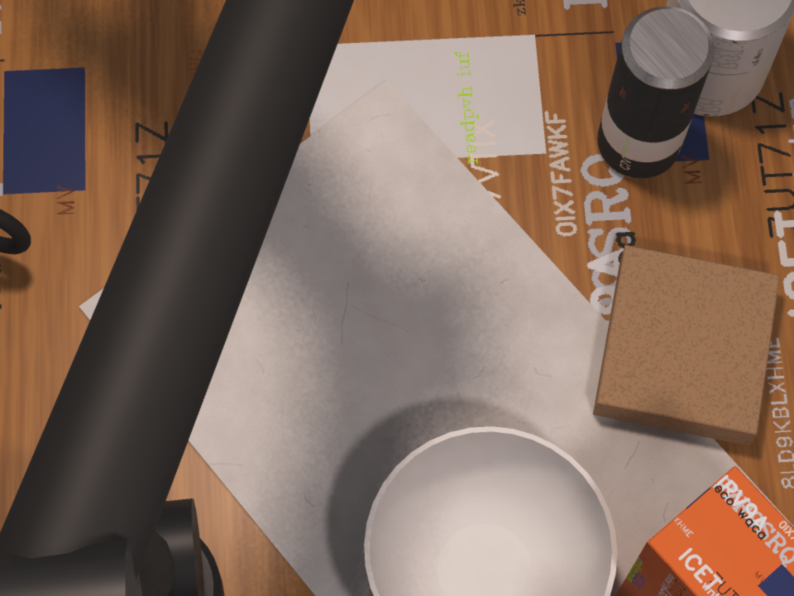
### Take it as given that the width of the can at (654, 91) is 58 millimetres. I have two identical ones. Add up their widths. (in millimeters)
That comes to 116 millimetres.

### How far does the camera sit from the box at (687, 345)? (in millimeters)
Depth: 1311 millimetres.

